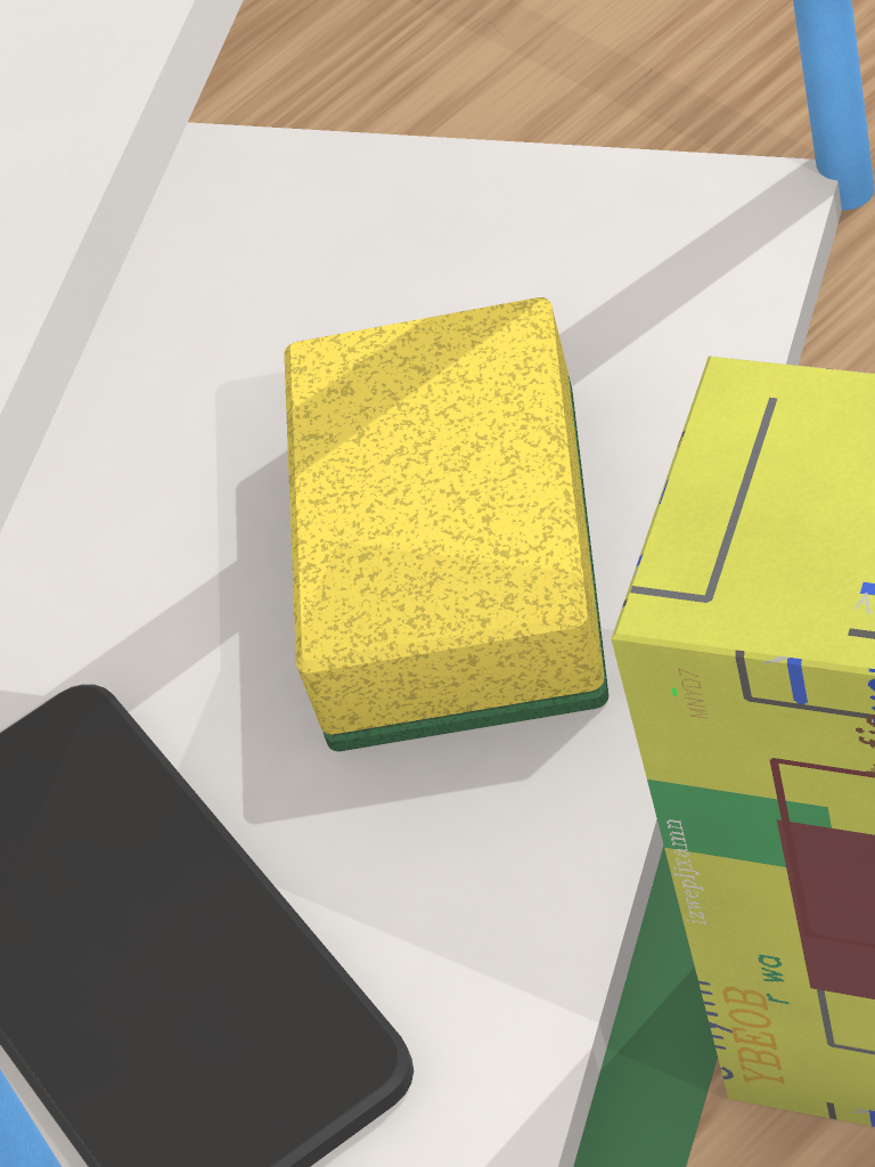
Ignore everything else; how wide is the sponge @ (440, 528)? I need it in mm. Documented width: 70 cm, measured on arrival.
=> About 70 millimetres, going by the photo. Is 70 cm a typo?
